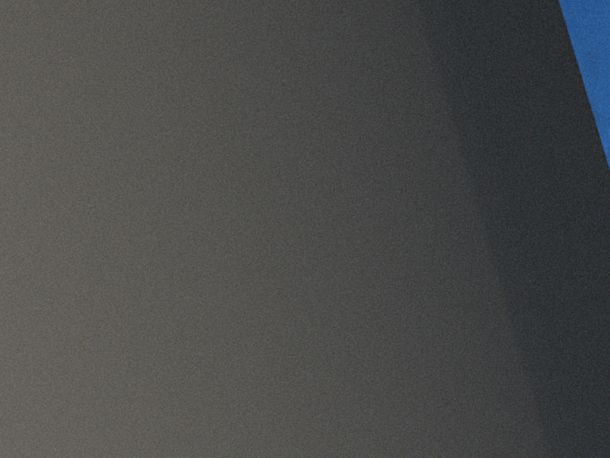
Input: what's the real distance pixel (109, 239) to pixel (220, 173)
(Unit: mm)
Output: About 10 millimeters.
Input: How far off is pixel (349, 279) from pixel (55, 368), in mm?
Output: The distance is about 25 millimeters.
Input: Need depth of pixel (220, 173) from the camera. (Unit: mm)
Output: The camera is 188 millimeters from pixel (220, 173).
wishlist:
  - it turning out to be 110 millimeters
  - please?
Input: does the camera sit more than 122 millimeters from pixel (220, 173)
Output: yes
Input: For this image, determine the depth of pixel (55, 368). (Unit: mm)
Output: The depth is 185 millimeters.
